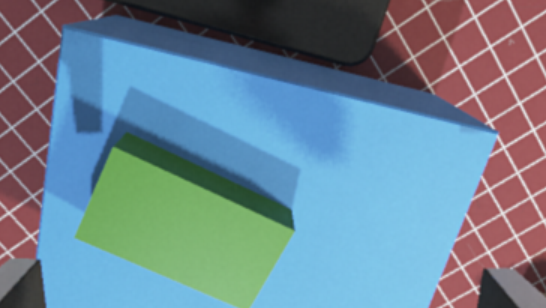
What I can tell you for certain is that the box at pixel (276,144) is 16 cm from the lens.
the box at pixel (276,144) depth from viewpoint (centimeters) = 16
